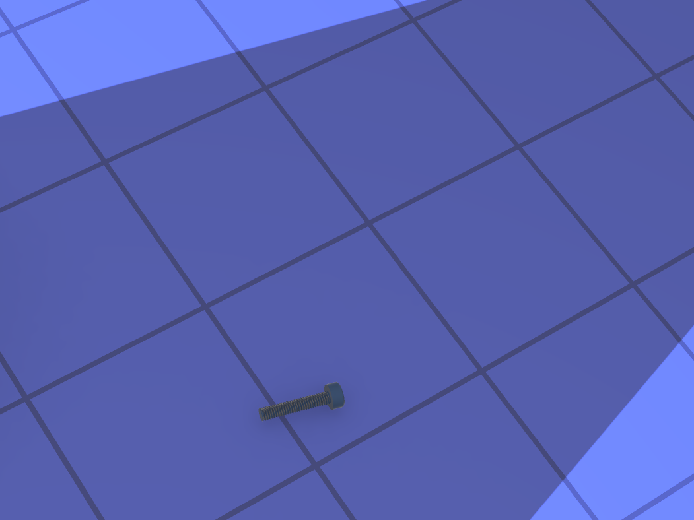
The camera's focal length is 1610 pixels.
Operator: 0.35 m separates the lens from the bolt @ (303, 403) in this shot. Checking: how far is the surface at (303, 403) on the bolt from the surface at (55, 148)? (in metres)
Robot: 0.089 m
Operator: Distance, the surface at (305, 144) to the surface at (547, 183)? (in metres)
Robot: 0.06 m
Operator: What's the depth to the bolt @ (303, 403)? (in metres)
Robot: It's 0.35 m away.
